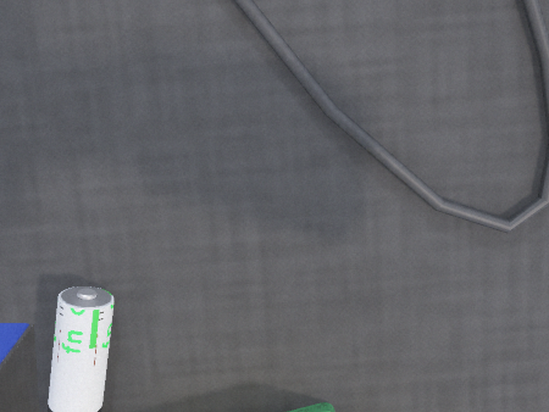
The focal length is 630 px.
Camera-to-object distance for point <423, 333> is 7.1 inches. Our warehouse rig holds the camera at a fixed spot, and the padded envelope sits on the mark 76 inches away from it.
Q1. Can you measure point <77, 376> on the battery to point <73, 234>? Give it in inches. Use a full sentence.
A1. The segment joining point <77, 376> on the battery and point <73, 234> has a length of 1.4 inches.

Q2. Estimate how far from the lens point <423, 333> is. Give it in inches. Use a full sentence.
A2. The camera sees point <423, 333> at a depth of 7.1 inches.

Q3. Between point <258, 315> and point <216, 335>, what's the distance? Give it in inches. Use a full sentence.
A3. The direct distance between point <258, 315> and point <216, 335> works out to 0.5 inches.

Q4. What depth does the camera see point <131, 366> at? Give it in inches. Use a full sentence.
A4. Point <131, 366> has a depth from the camera of 7 inches.

